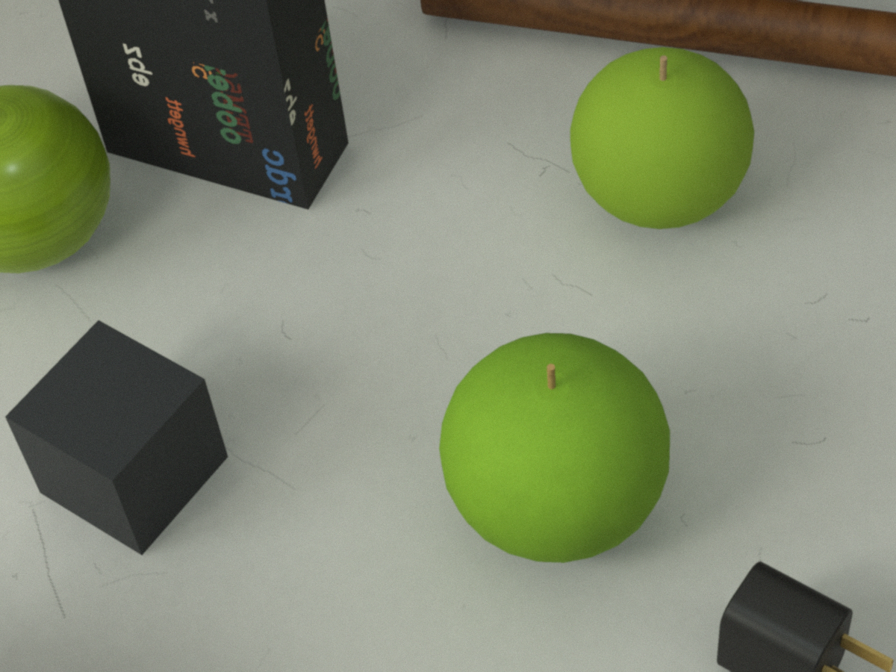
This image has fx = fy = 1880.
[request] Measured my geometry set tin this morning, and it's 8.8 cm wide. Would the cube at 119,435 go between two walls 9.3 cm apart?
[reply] Yes
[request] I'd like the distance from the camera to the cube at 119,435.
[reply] Somewhere near 61.6 cm.
